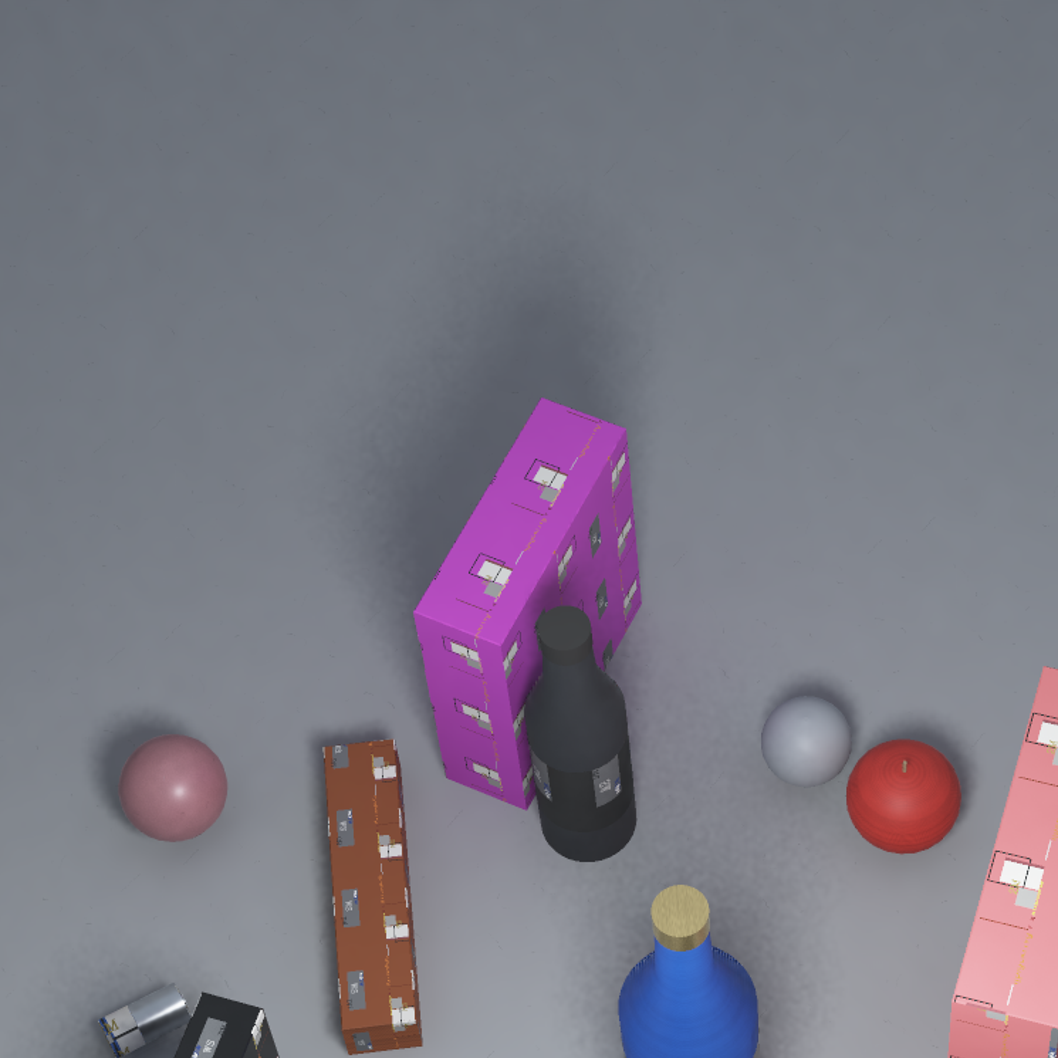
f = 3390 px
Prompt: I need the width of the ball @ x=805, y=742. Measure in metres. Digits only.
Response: 0.06

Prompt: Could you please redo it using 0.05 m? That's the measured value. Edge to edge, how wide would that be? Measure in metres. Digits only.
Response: 0.05

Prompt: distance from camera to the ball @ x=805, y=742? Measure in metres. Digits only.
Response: 1.89

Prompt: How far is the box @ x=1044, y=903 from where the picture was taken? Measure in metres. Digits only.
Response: 1.58

